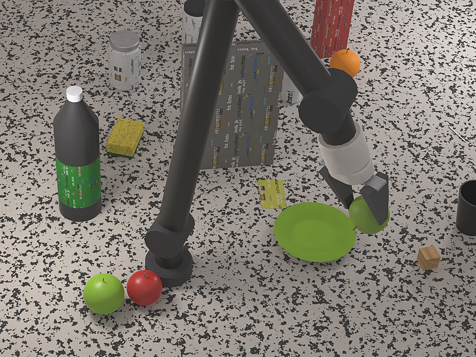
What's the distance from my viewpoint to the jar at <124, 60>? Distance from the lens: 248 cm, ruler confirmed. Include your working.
Depth ≈ 248.0 cm, as given
No estimate is needed, so the answer is 248.0 cm.
